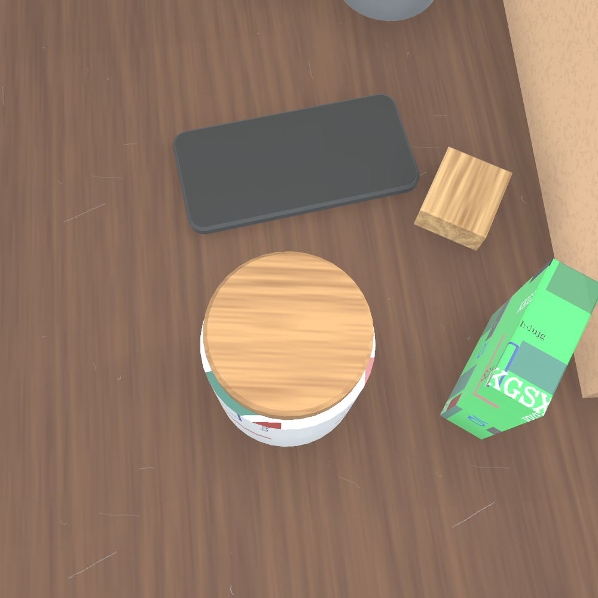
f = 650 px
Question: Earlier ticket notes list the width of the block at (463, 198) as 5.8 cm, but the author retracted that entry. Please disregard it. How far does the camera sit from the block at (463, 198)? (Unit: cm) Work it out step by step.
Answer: Real size ≈ 4.2 cm
Opposite edges: (431, 185), (495, 212)
Size in the image = √((495 − 431)² + (212 − 185)²) = 69 px
Depth = focal length × real size / size in the image = 650 × 4.2 / 69 = 39.6 cm
